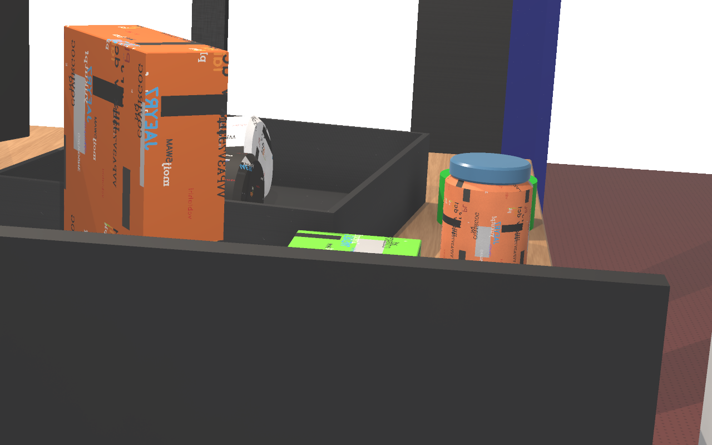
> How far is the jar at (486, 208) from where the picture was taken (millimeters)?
1136 mm
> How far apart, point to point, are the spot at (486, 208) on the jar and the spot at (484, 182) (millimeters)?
22 mm
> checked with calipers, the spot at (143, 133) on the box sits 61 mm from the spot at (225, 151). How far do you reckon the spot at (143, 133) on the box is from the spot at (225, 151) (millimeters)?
61 mm
